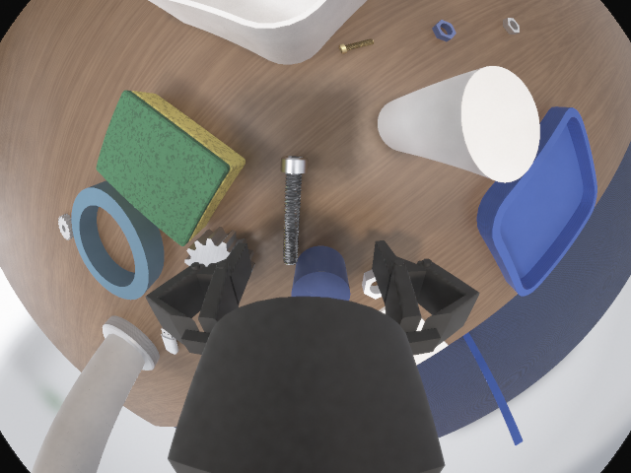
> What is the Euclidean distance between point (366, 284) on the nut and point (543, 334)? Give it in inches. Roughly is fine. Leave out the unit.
105
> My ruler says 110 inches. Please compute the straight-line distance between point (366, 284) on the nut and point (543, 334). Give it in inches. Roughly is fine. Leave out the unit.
110
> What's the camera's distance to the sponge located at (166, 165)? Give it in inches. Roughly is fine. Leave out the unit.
4
